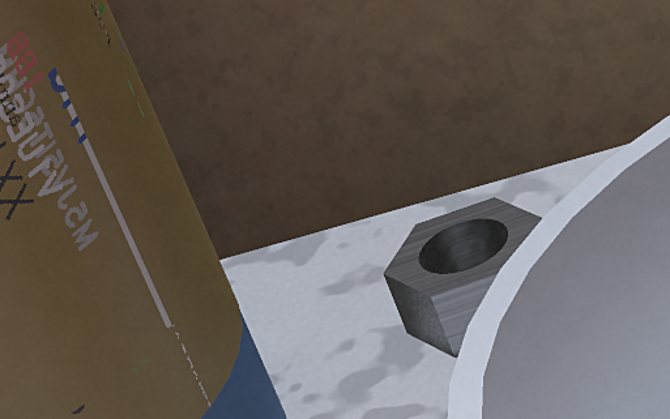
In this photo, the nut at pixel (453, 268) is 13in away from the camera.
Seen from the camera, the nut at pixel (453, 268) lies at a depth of 13in.
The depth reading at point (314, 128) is 13.7in.
